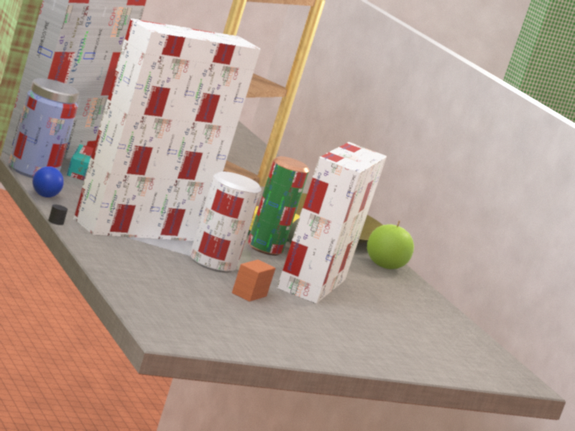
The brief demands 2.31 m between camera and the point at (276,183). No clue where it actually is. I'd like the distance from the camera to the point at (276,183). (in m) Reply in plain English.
The depth at the point at (276,183) is 2.34 m.
